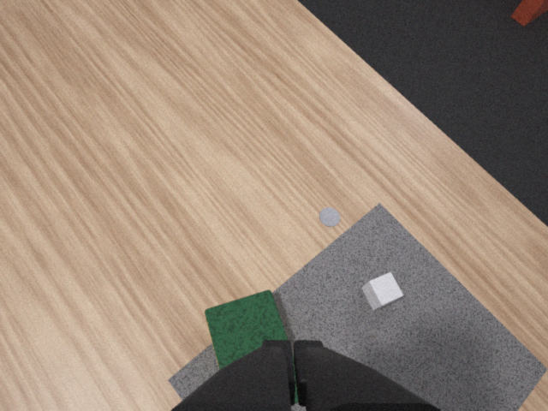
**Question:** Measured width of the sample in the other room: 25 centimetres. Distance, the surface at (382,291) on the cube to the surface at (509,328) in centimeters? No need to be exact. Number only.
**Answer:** 16

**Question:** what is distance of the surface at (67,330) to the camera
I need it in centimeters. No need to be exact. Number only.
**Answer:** 40

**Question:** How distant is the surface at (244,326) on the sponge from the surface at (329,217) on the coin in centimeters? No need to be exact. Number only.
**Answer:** 17

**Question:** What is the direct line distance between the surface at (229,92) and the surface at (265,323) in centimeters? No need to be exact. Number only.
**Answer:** 31

